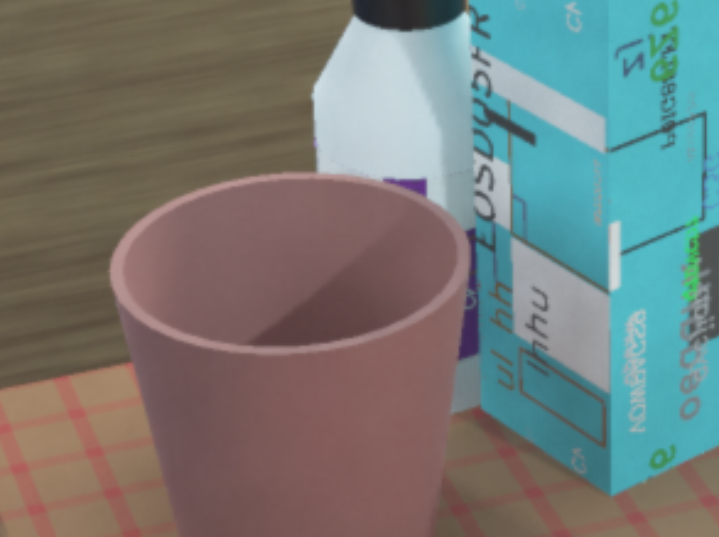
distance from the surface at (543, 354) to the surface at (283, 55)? 42.5 centimeters
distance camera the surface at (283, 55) 122.1 centimeters
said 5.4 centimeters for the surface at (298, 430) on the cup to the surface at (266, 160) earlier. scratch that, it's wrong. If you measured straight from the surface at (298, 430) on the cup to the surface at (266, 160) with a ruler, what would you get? 52.5 centimeters
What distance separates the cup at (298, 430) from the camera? 72.3 centimeters
